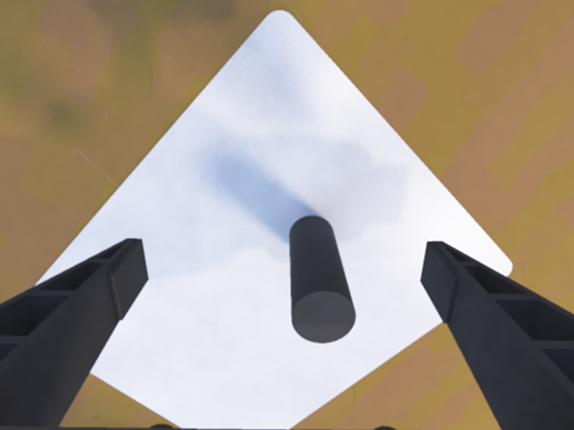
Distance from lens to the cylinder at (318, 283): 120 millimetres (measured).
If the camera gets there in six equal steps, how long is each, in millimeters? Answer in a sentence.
Going by the figure you gave, it's 20 millimetres.
